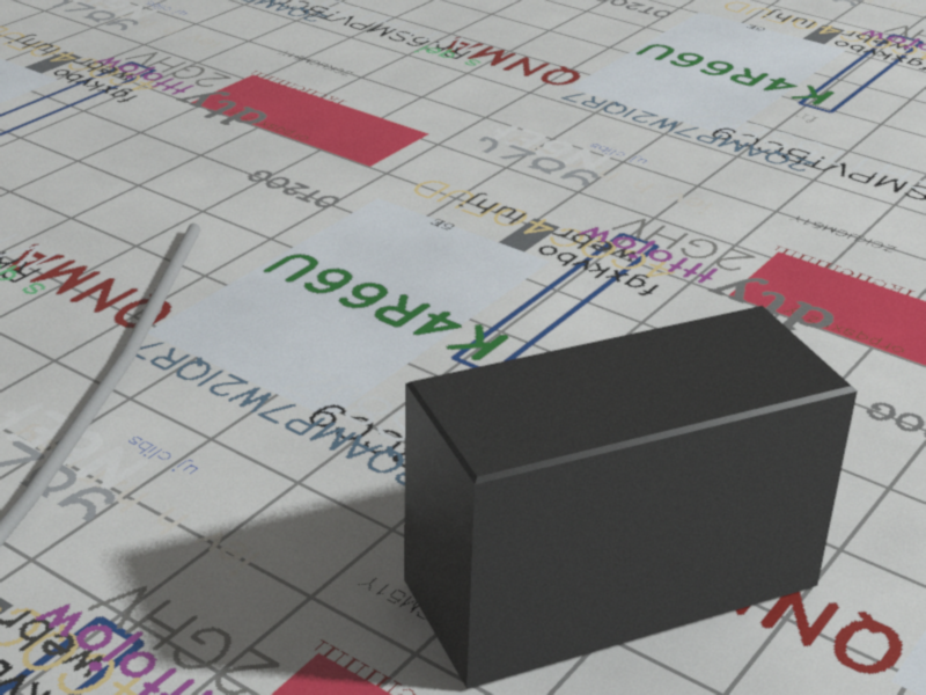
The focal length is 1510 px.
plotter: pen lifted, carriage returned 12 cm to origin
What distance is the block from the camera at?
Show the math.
Real span ≈ 7.3 cm
Endpoints: (599, 341), (661, 630)
Apparent span = √((661 − 599)² + (630 − 341)²) = 296 px
Distance = focal length × real span ÷ apparent span = 1510 × 7.3 ÷ 296 = 37.2 cm
